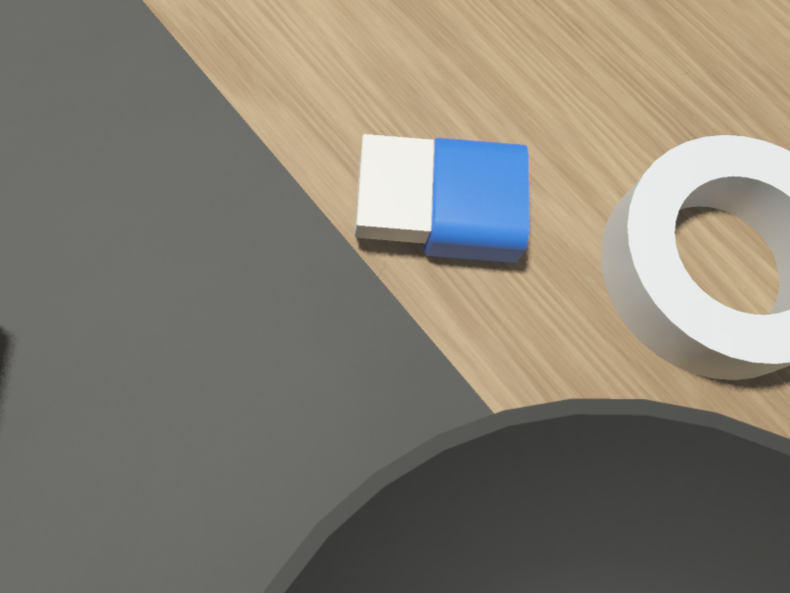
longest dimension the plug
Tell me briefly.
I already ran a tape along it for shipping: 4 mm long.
That 4 mm doesn't fit this picture. I'd estimate 4cm.
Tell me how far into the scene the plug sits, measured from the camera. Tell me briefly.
Its depth is about 20cm.
